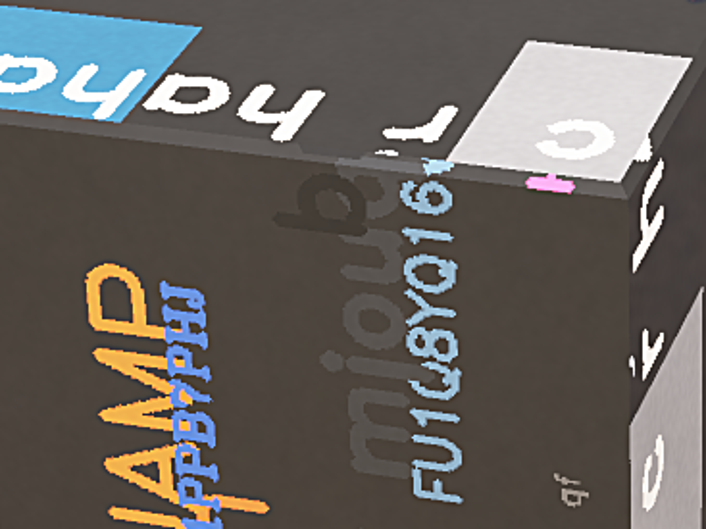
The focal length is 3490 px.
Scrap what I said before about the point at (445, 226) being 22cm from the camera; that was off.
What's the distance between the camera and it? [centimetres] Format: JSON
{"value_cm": 23.8}
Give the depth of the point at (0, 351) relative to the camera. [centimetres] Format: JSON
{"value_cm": 25.6}
